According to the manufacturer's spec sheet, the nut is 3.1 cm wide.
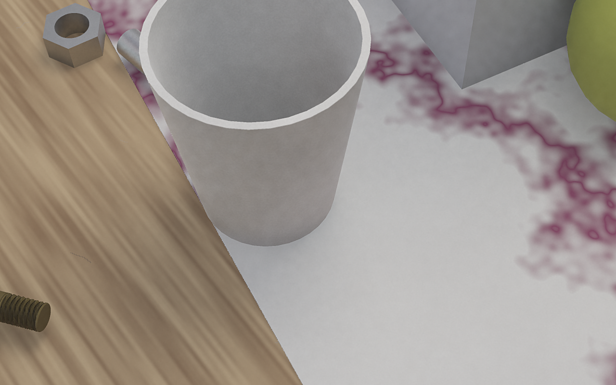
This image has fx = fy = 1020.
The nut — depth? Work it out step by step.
Actual size = 3.1 cm (given)
Opposite edges: (45, 47), (103, 23)
Apparent size = sqrt((103 - 45)^2 + (47 - 23)^2) = 63 px
Distance = focal length * actual size / apparent size = 1020 * 3.1 / 63 = 50.2 cm
